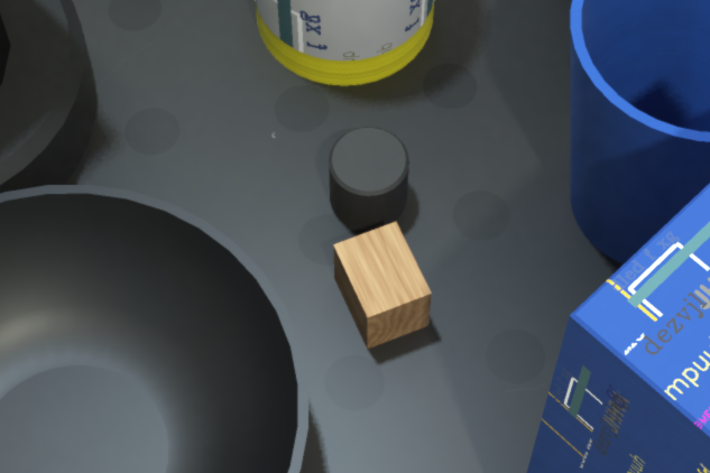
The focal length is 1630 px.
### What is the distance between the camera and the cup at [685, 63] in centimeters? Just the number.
50.9

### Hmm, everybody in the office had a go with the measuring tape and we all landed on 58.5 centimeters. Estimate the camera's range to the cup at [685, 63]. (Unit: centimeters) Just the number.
58.5

